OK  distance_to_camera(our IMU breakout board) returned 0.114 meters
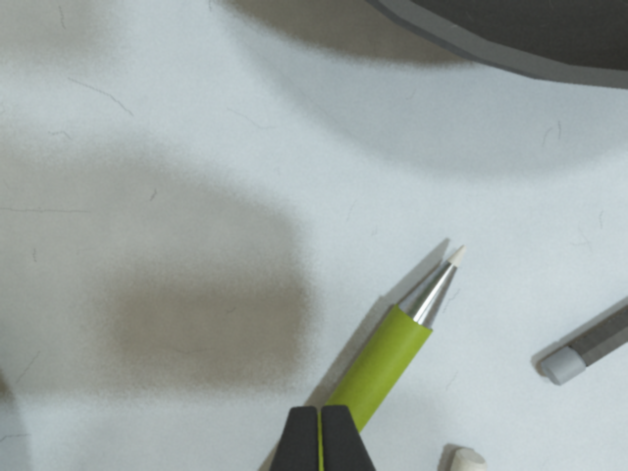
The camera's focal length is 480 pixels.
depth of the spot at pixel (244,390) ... 0.152 meters
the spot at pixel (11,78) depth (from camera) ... 0.14 meters
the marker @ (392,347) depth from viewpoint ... 0.137 meters
